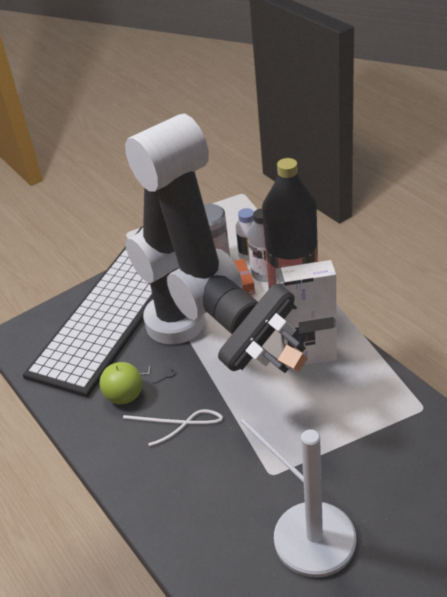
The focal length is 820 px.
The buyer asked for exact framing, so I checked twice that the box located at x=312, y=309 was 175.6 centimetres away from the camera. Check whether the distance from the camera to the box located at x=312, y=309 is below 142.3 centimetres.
No.

